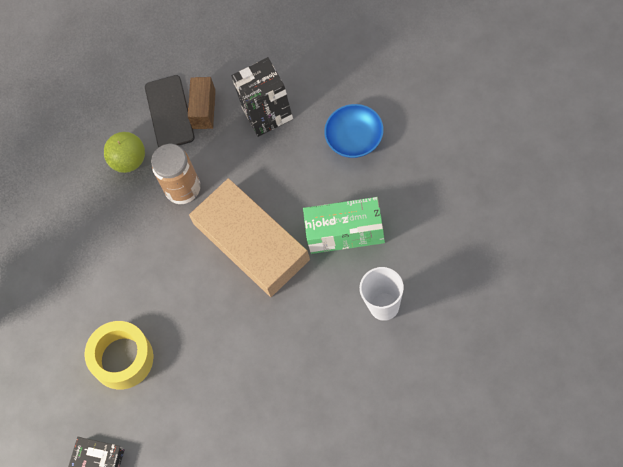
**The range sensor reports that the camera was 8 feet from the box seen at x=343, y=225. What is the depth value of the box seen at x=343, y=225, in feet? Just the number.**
8

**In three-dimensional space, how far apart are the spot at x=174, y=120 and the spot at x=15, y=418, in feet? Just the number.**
2.3

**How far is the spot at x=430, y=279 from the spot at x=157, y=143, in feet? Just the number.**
2.1

